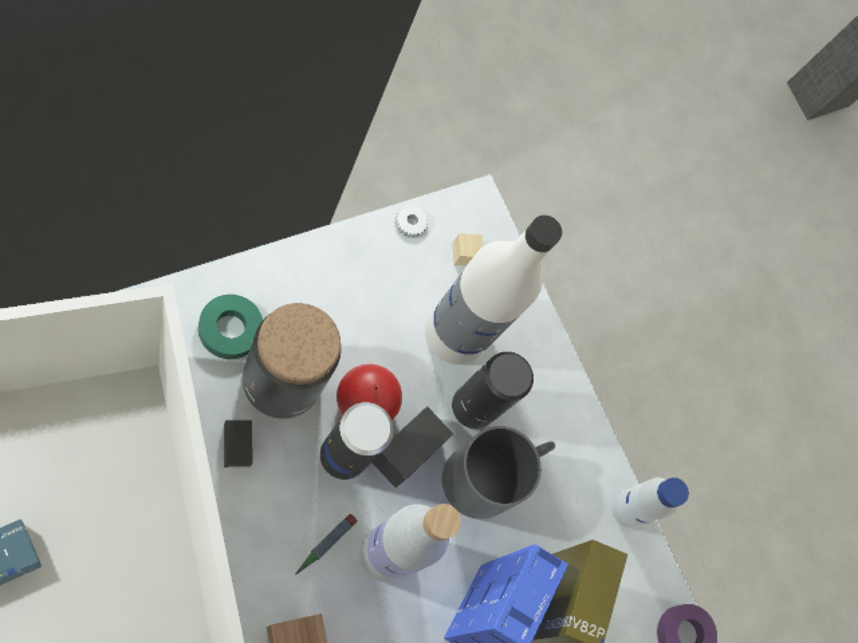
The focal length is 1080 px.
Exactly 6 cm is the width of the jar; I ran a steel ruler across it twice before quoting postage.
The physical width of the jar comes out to 6 cm.
